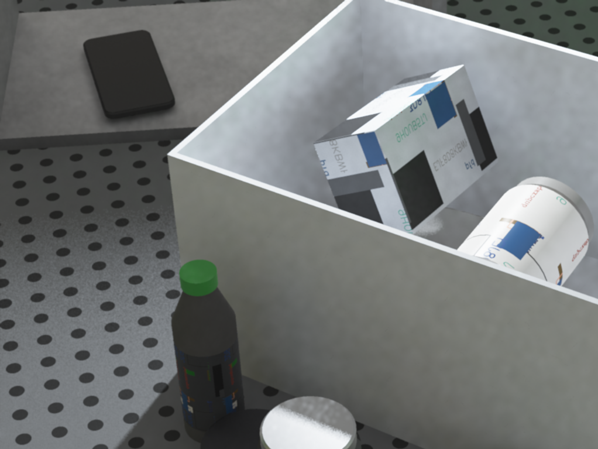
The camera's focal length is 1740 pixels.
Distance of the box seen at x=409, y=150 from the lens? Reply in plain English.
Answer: The distance from the camera to the box seen at x=409, y=150 is 1.47 m.
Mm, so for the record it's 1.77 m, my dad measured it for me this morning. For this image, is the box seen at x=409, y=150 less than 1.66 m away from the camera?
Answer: no
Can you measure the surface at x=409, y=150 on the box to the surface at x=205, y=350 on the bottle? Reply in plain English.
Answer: The distance from the surface at x=409, y=150 on the box to the surface at x=205, y=350 on the bottle is 0.29 m.
